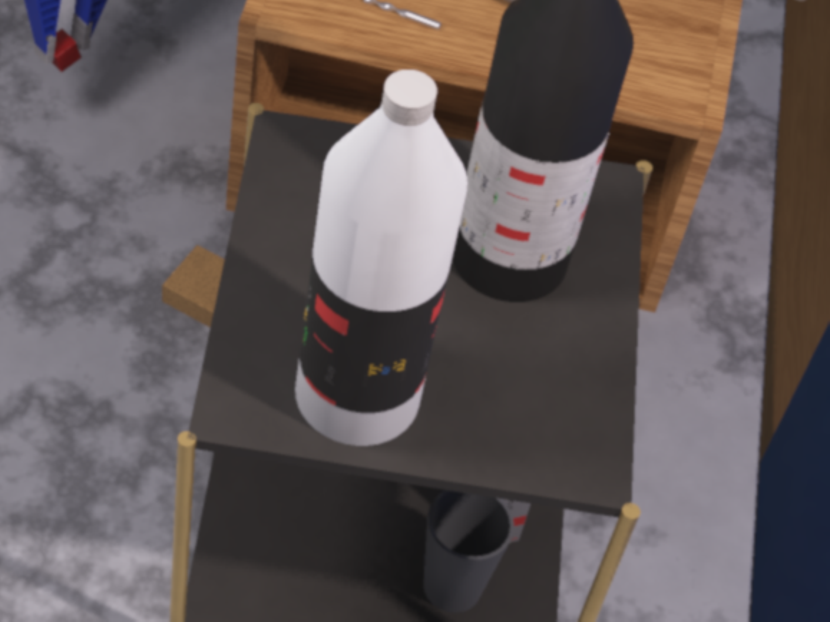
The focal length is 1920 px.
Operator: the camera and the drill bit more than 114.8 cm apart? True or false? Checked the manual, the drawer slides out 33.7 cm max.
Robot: True
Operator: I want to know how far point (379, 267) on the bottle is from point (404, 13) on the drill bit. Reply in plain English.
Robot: Taking depth into account, point (379, 267) on the bottle and point (404, 13) on the drill bit are 55.3 cm apart.
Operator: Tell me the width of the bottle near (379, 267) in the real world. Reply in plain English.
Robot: The true width of the bottle near (379, 267) is 8.5 cm.
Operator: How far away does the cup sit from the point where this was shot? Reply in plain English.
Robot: The cup is at a depth of 158.8 cm.
